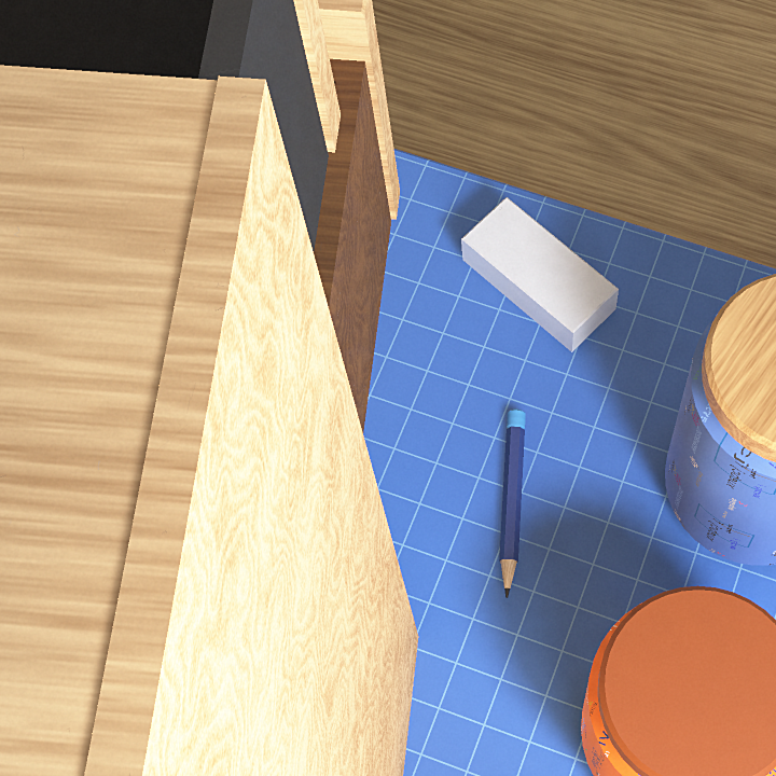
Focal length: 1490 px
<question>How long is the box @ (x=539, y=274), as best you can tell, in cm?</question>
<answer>7.4cm</answer>
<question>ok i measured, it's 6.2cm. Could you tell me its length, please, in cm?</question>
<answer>6.2cm</answer>
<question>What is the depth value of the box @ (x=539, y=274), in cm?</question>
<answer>57.1cm</answer>
